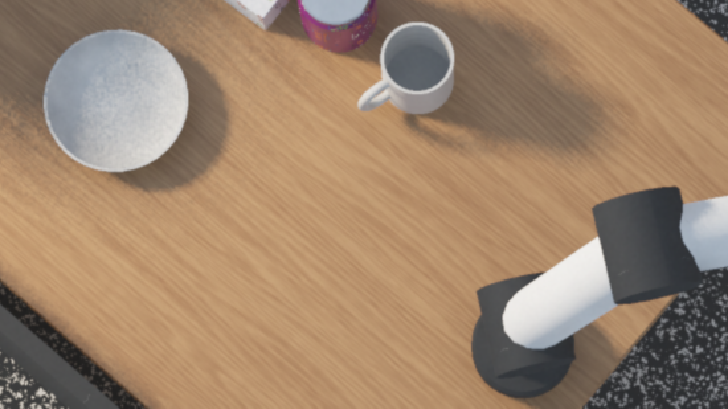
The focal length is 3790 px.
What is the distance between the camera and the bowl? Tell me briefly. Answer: The camera depth at the bowl is 4 metres.
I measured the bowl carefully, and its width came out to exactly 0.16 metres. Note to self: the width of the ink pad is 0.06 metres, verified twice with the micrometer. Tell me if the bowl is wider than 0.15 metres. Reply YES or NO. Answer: YES
